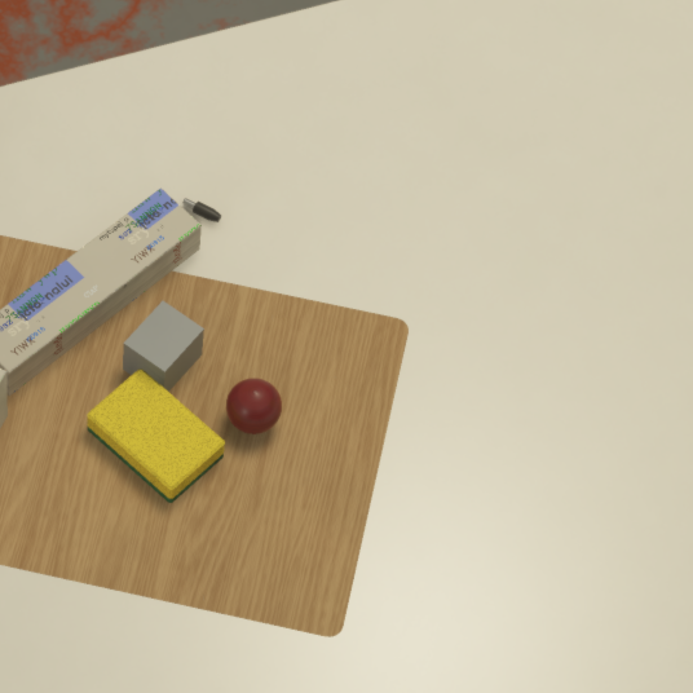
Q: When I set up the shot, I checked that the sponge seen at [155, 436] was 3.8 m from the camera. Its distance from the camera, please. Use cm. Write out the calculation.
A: Distance from the camera ~ 380.0 cm (given)
There's nothing to calculate: the depth is 380.0 cm.
